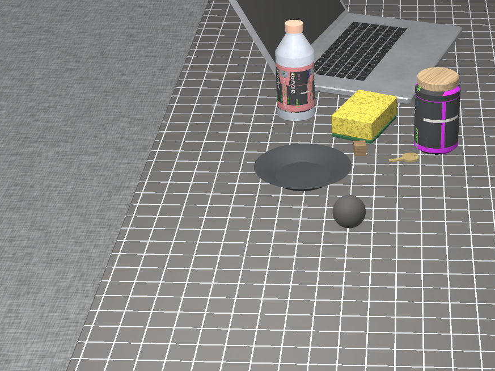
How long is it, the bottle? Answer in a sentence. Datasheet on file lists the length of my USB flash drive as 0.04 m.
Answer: The longest visible dimension of the bottle is 0.17 m.
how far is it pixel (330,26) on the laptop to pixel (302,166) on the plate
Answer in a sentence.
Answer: Measured in 3D, the distance from pixel (330,26) on the laptop to pixel (302,166) on the plate is 0.56 m.
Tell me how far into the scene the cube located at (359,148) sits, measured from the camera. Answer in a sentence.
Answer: Seen from the camera, the cube located at (359,148) lies at a depth of 2.05 m.
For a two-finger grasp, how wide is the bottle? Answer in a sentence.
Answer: The bottle measures 0.06 m across.
